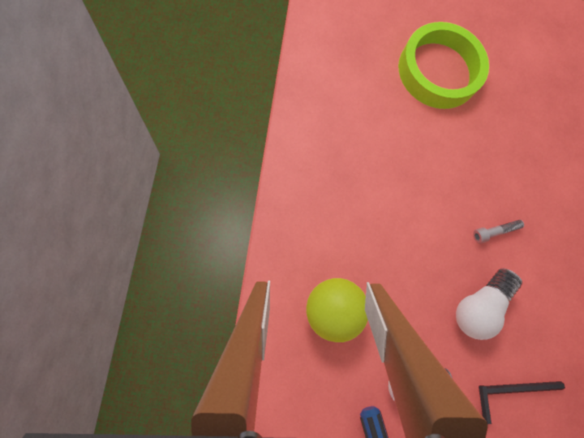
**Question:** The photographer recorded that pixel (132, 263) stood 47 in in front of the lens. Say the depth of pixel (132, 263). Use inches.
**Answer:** 47 in

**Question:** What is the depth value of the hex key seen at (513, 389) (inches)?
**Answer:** 15.8 in

